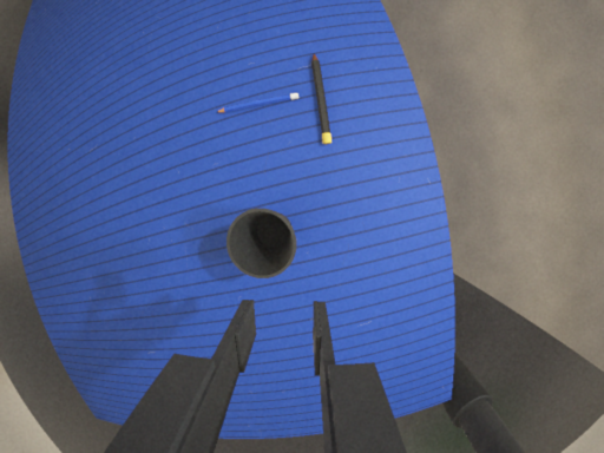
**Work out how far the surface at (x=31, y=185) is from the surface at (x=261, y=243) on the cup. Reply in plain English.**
Going straight from the surface at (x=261, y=243) on the cup to the surface at (x=31, y=185) covers 509 millimeters.

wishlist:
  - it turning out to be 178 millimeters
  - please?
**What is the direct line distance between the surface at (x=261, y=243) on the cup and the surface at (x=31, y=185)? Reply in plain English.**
The straight-line distance between the surface at (x=261, y=243) on the cup and the surface at (x=31, y=185) is 509 millimeters.

